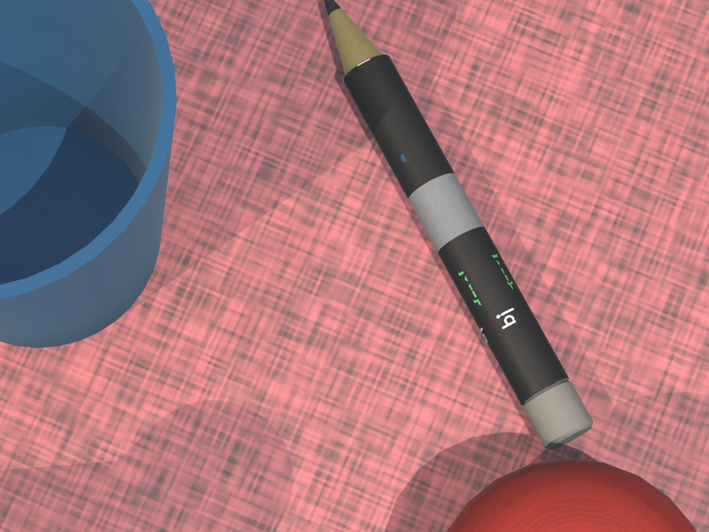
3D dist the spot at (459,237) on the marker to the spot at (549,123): 4.4 centimetres.
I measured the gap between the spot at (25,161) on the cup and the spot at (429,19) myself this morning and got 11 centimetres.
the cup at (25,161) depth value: 51.5 centimetres.
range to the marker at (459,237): 50 centimetres.
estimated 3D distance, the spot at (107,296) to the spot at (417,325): 8.4 centimetres.
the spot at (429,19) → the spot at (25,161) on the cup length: 11 centimetres.
